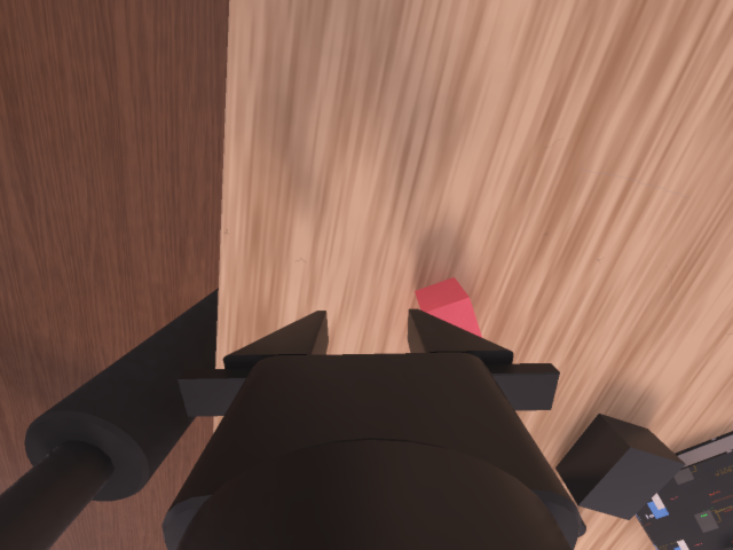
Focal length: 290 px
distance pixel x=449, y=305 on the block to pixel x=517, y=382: 57 mm.
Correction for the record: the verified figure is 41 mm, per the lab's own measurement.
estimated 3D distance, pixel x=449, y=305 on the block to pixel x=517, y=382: 41 mm.
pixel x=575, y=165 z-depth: 109 mm.
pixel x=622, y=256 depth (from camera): 120 mm.
